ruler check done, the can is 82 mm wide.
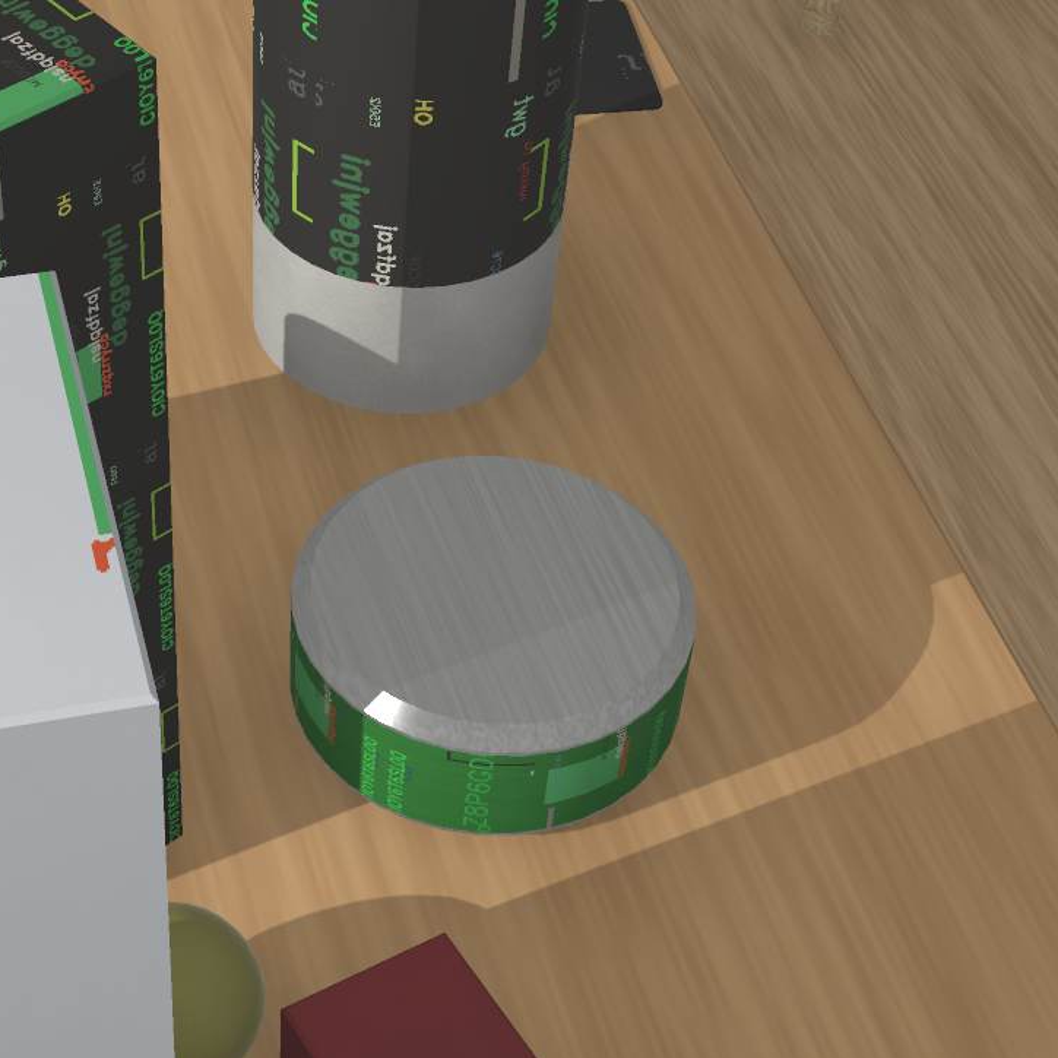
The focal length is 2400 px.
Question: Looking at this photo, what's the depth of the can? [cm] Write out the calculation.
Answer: Real size ≈ 8.2 cm (given)
Edges: (291, 641), (692, 650)
Size in pixels = √((692 - 291)² + (650 - 641)²) = 401 px
Distance from the camera = focal length · real size / size in pixels = 2400 · 8.2 / 401 = 49.1 cm
